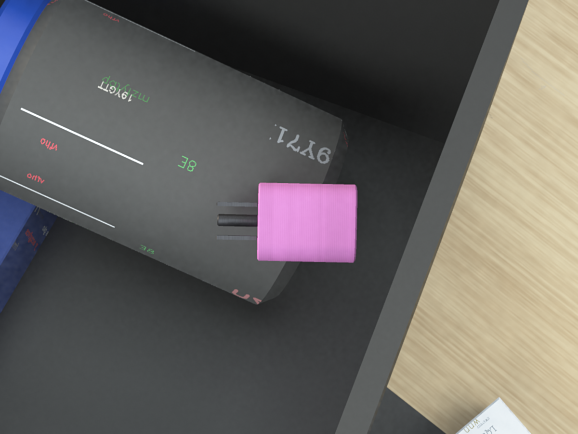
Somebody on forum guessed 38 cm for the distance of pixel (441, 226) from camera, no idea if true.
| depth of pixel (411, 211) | 65 cm. |
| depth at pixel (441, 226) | 47 cm. |
